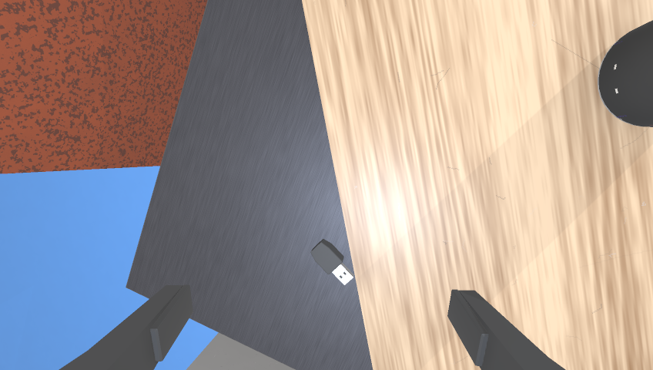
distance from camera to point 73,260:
117.2 centimetres
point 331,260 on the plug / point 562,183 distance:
14.2 centimetres
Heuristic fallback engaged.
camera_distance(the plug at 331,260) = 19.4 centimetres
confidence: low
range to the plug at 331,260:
18.4 centimetres
